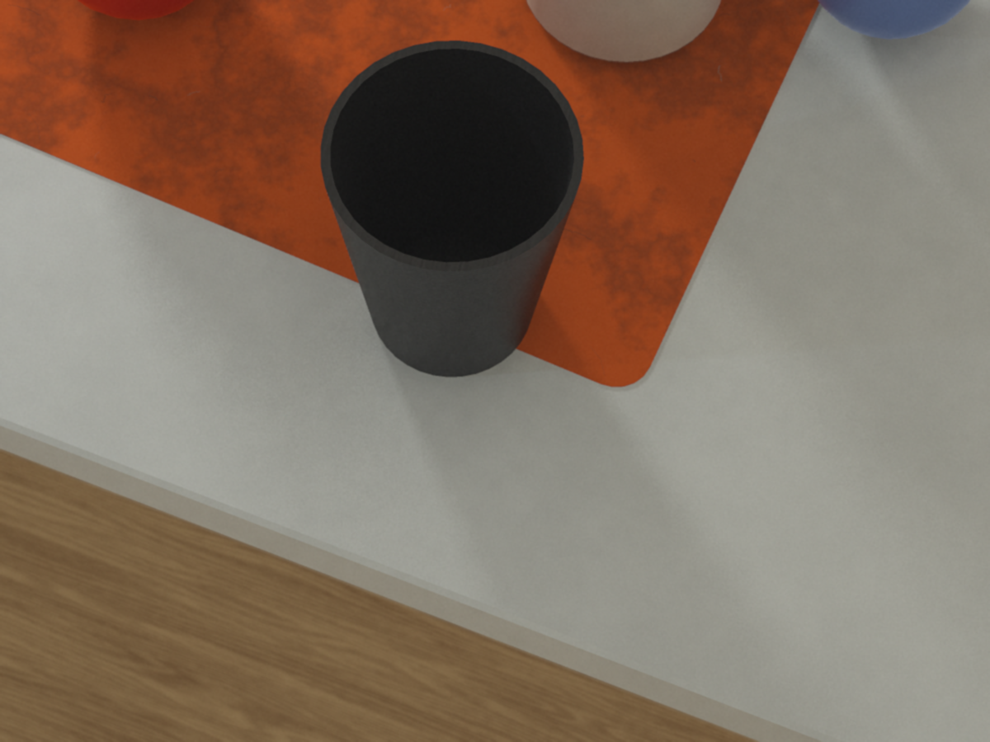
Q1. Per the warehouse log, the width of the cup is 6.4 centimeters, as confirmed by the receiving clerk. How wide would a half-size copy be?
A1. 3.2 centimeters.

